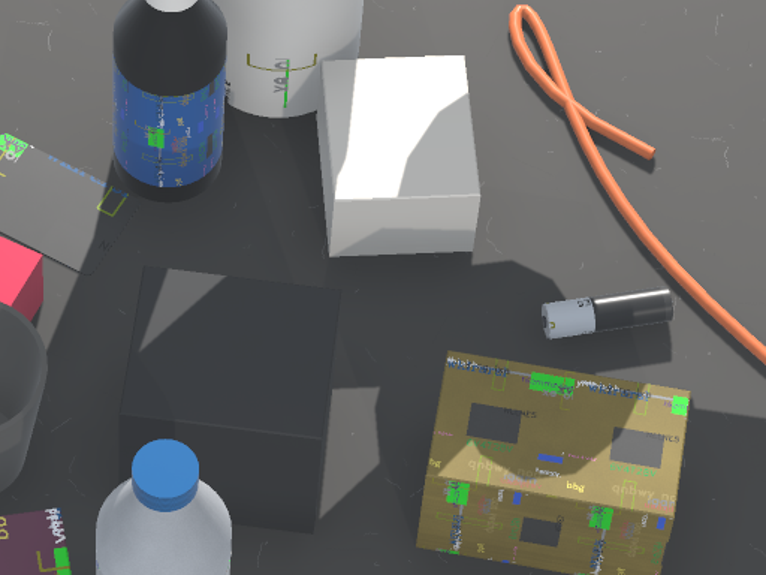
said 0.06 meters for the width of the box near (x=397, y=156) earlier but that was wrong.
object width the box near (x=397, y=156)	0.08 meters
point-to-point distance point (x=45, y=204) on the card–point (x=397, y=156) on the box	0.19 meters
